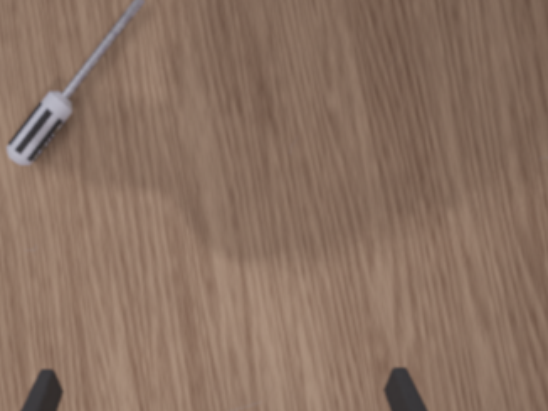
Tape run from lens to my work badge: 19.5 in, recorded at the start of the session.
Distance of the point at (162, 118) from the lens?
8.9 in
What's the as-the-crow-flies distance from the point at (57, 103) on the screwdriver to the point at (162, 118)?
2.1 in
